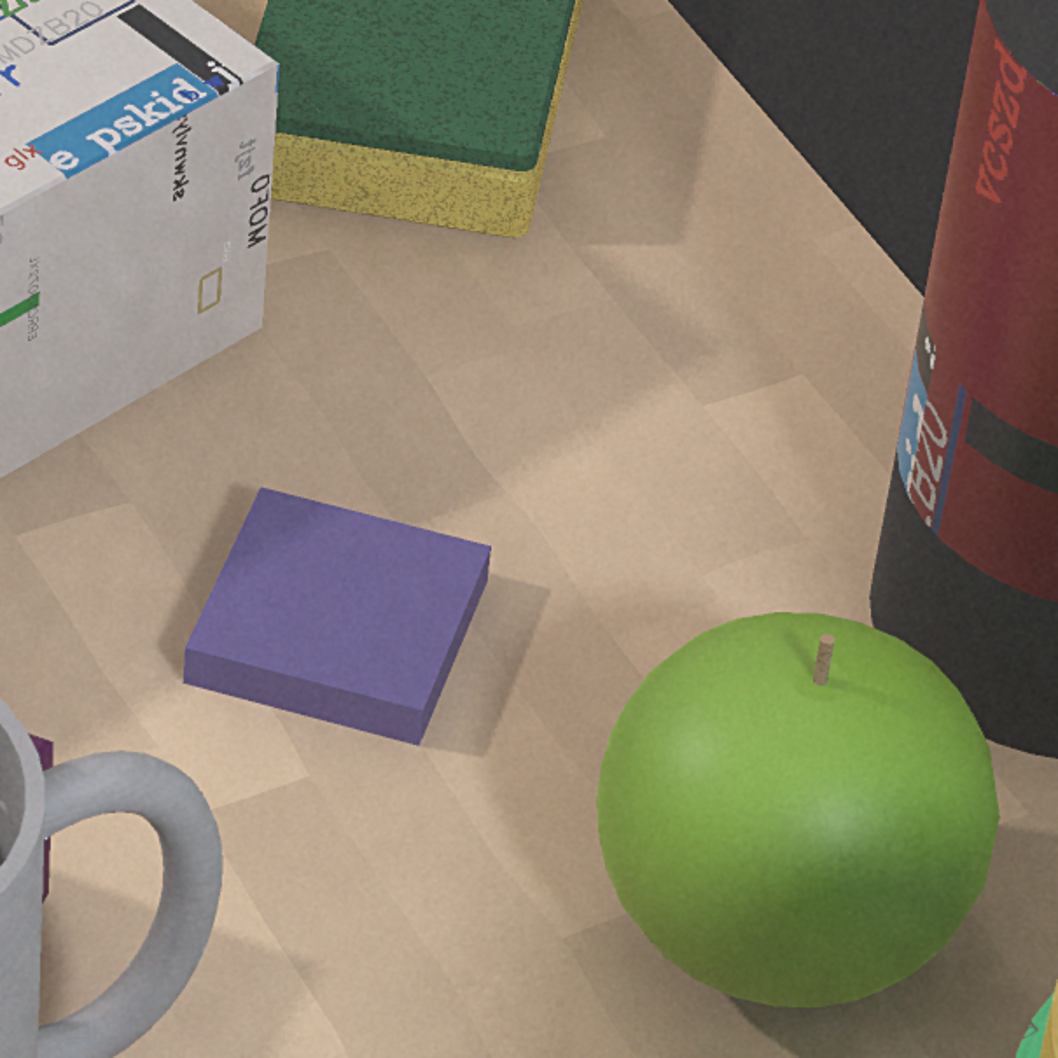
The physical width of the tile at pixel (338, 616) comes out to 1.9 in.
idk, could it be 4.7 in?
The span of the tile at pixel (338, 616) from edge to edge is 1.9 in.
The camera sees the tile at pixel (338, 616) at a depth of 37.9 in.
